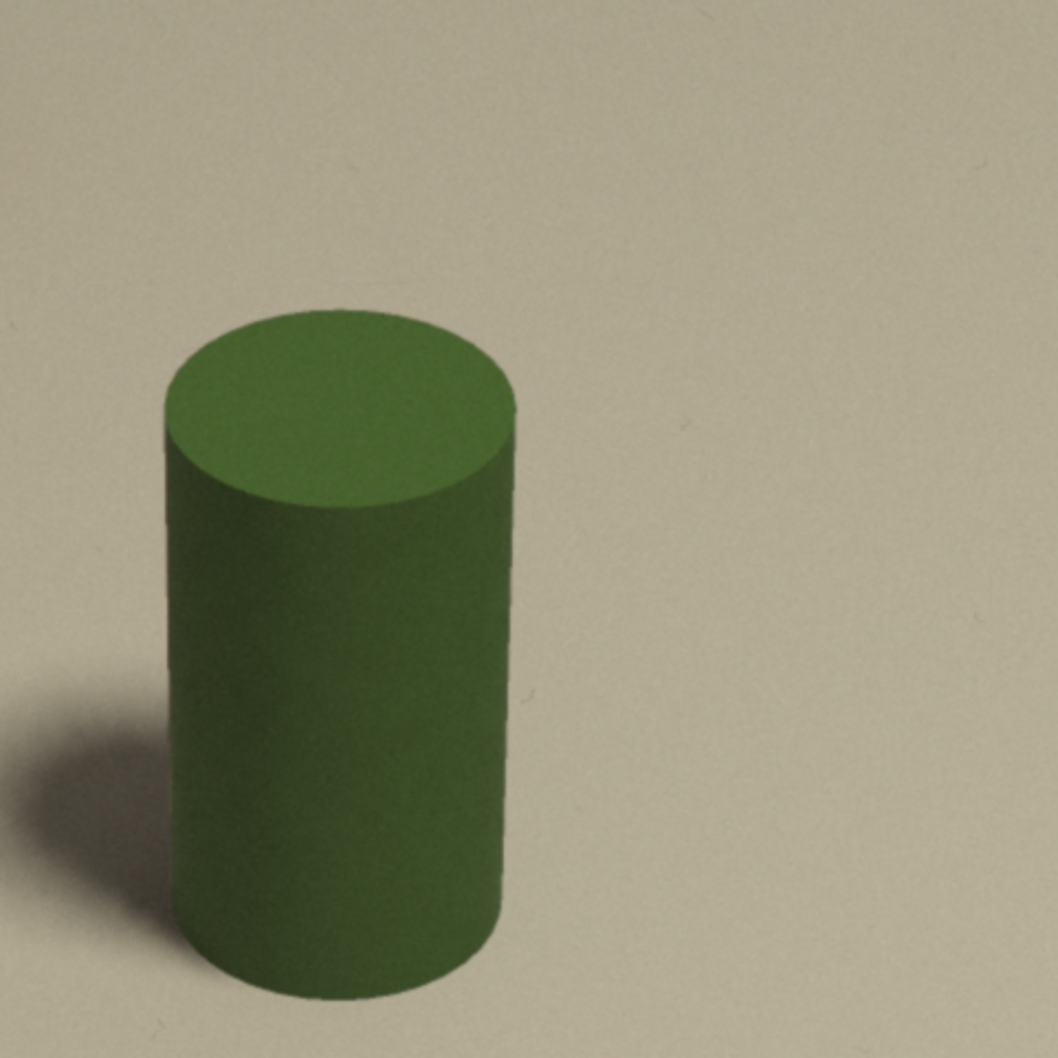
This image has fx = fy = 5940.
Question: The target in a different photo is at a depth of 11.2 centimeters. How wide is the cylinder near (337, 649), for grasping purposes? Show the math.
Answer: Depth ≈ 79.4 cm
Opposite edges: (168, 655), (509, 655)
Apparent span = 509 − 168 = 341 px
Actual span = depth × apparent span / focal length = 79.4 × 341 / 5940 = 4.6 cm
